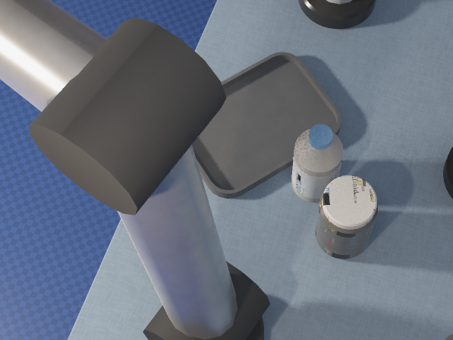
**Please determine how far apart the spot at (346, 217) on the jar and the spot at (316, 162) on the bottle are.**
0.09 metres.

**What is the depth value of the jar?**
1.23 metres.

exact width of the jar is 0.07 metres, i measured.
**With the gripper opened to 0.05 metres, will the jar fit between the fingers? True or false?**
False.

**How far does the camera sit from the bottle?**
1.25 metres.

